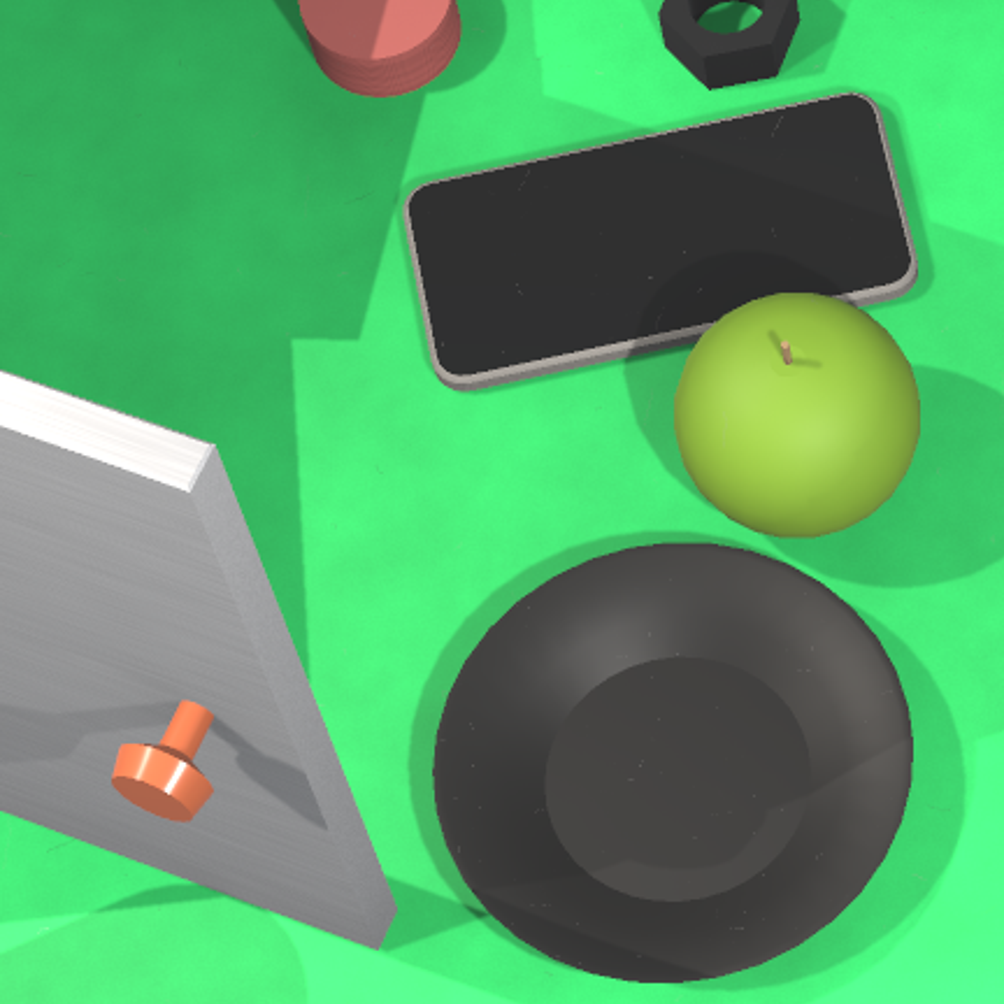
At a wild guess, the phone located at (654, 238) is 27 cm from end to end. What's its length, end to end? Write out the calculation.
Depth ≈ 160.8 cm
Opposite edges: (419, 292), (898, 189)
Span in the image = √((898 - 419)² + (292 - 189)²) = 490 px
Focal length ≈ 5140 px
Physical span = depth · span in the image / focal length = 160.8 · 490 / 5140 = 15.3 cm
